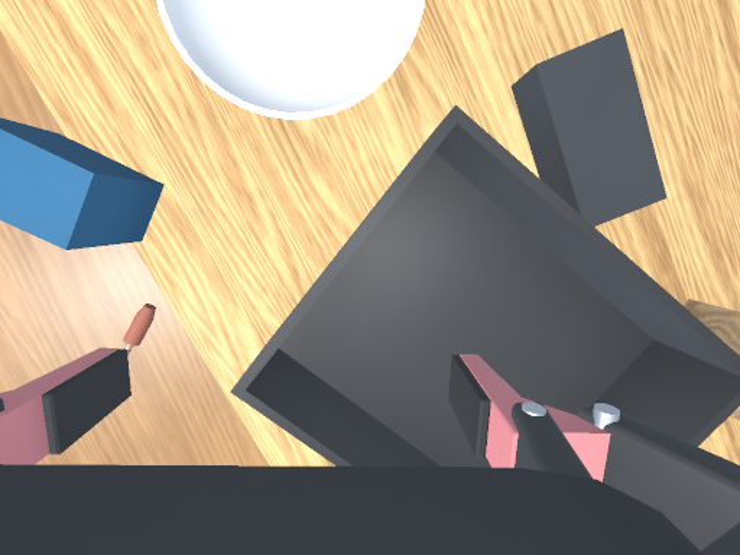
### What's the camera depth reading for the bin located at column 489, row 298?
0.213 m

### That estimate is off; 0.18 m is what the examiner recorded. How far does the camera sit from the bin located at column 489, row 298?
0.18 m

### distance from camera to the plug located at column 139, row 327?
0.176 m

